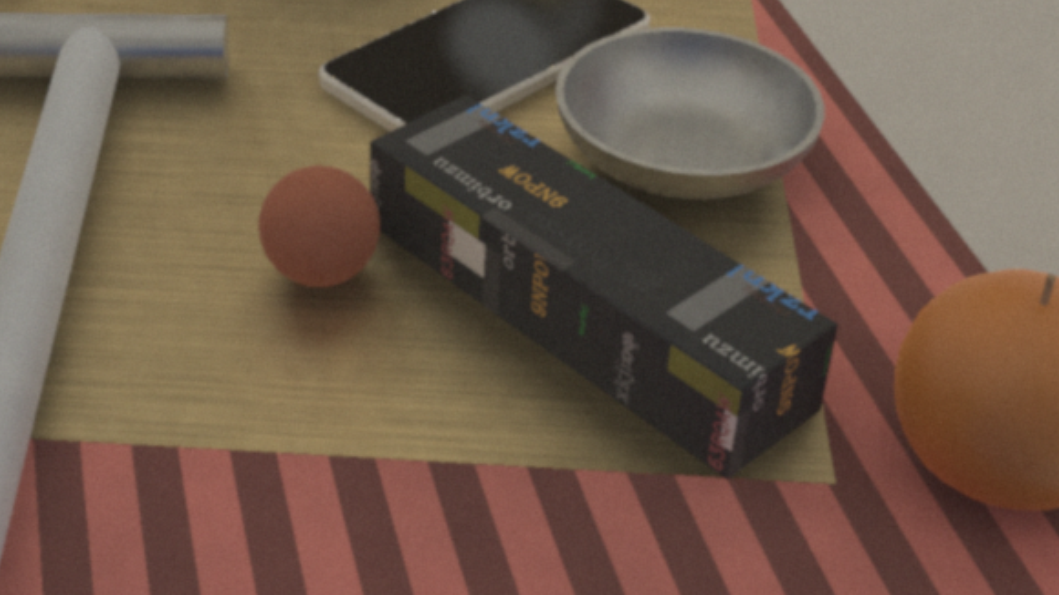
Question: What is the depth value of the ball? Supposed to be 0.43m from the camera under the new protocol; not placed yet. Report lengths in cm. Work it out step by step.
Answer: Real size: about 4.1 cm
Edges: (260, 226), (378, 226)
Size in the image = 378 - 260 = 118 px
Focal length: about 1750 px
Distance = focal length * real size / size in the image = 1750 * 4.1 / 118 = 60.8 cm
